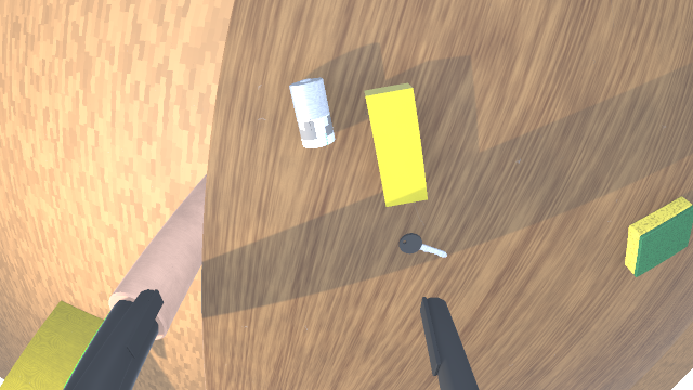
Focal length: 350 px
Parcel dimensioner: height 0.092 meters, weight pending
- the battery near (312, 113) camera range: 0.249 meters
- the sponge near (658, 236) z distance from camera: 0.296 meters
